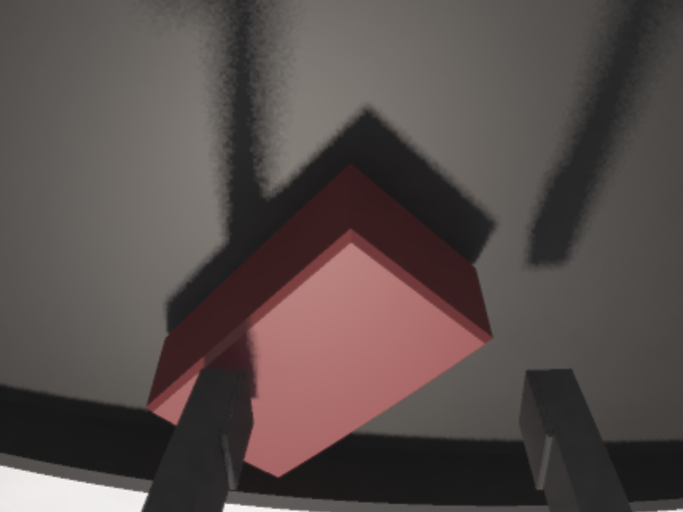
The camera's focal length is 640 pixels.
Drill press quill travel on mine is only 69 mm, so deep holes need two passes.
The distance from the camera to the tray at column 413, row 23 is 103 mm.
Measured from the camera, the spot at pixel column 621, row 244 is 130 mm away.
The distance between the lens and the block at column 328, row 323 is 112 mm.
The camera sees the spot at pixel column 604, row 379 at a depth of 158 mm.
